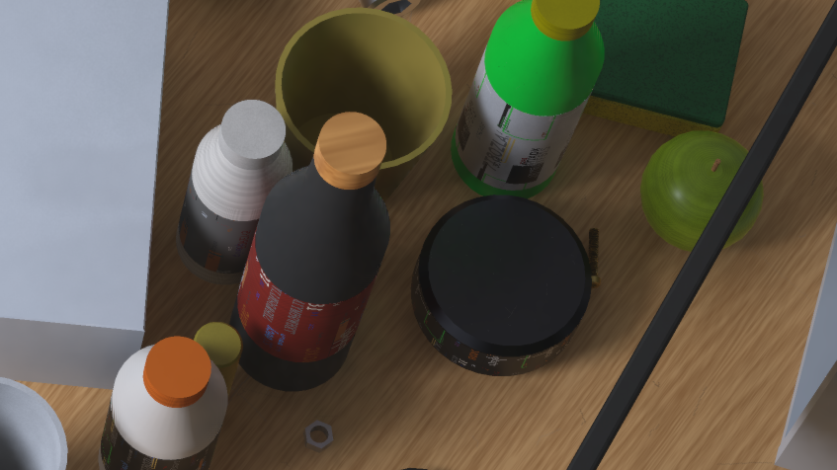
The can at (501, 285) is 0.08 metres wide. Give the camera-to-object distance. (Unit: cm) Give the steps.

True span = 8.0 cm (as stated)
Edges: (423, 247), (578, 324)
Apparent span = √((578 − 423)² + (324 − 247)²) = 173 px
Focal length ≈ 4260 px
Distance = focal length × true span ÷ apparent span = 4260 × 8.0 ÷ 173 = 197.0 cm
